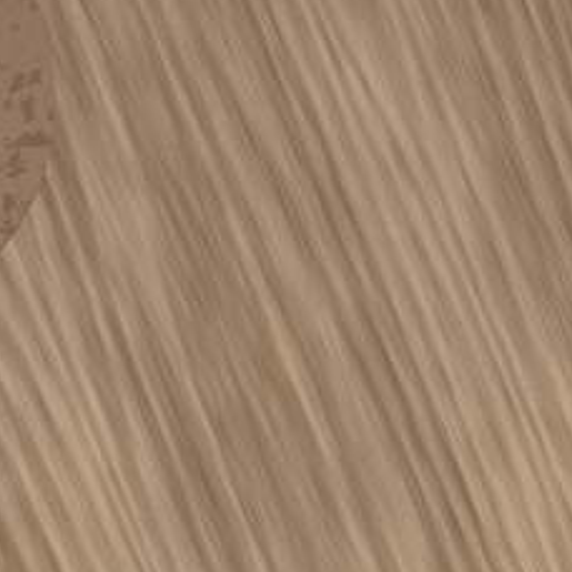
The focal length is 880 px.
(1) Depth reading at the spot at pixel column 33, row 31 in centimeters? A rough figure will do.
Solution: 18 cm
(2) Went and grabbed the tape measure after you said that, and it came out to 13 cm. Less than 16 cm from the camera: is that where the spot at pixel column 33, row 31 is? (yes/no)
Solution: yes
